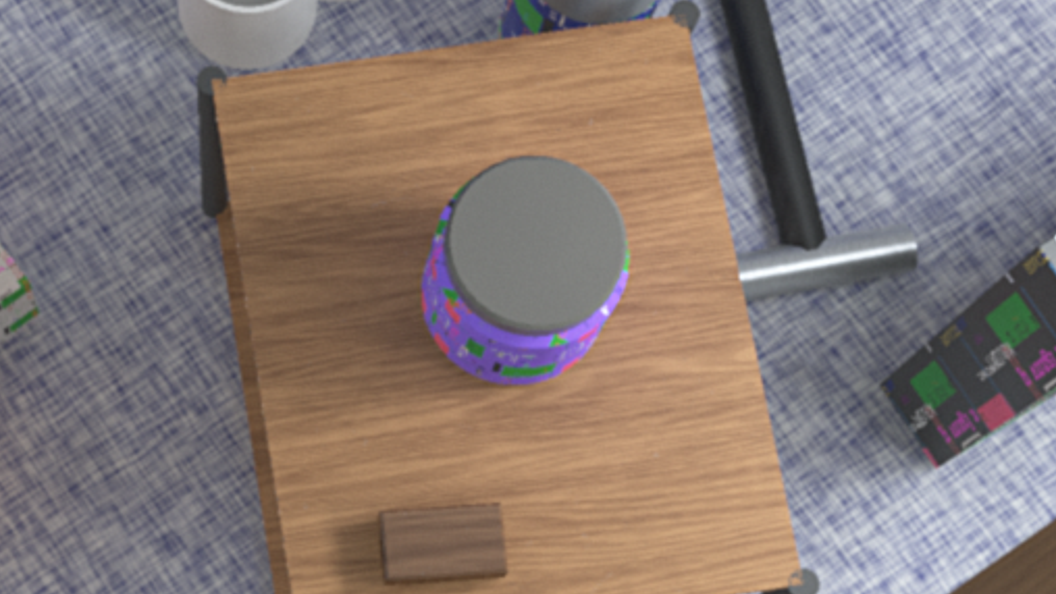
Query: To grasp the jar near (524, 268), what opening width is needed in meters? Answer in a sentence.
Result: That'd be about 0.08 meters.
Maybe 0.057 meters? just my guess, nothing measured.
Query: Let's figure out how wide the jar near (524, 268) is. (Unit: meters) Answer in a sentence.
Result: That'd be about 0.08 meters.
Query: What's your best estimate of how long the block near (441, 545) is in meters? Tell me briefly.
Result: About 0.054 meters, I think.
